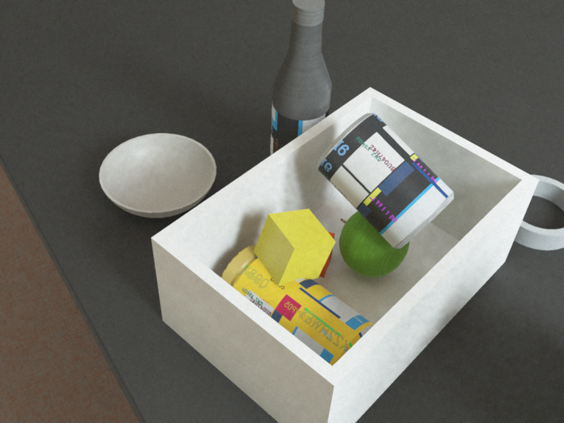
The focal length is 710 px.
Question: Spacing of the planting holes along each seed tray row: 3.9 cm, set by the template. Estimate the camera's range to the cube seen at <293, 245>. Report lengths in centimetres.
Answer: 60.2 cm

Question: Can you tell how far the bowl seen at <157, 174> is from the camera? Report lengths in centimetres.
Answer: 81.4 cm

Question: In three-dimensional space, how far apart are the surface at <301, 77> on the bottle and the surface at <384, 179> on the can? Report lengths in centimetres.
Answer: 14.4 cm

